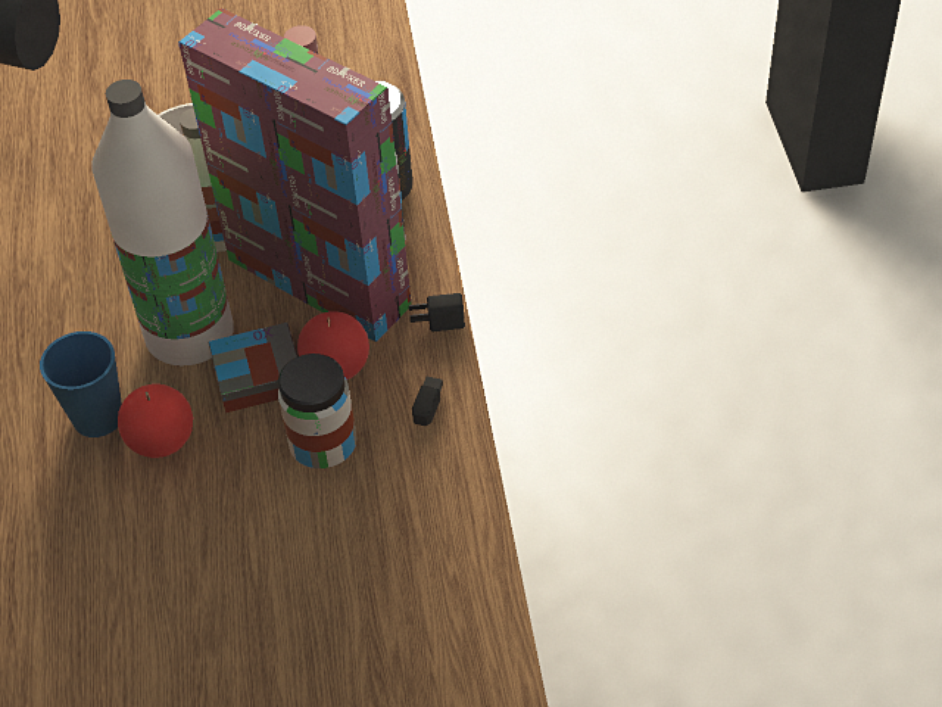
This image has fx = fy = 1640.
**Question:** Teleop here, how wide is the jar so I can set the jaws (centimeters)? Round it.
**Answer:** 6

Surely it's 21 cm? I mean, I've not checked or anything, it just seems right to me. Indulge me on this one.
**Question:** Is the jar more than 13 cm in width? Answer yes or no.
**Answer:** no

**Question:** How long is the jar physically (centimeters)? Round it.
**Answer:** 11

